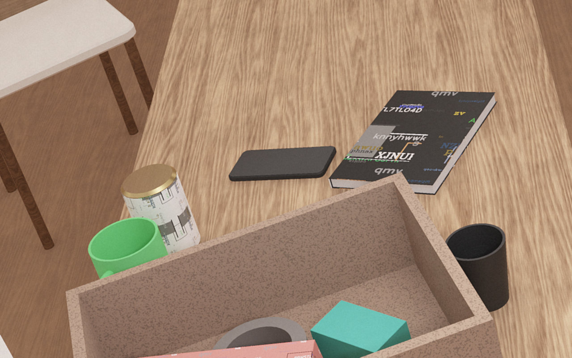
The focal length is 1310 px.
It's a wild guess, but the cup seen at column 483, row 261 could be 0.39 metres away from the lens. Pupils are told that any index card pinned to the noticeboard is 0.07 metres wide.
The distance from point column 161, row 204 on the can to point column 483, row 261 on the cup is 0.44 metres.
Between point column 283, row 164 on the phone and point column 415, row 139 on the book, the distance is 0.19 metres.
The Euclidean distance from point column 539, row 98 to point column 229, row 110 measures 0.48 metres.
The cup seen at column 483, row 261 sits 1.37 metres from the camera.
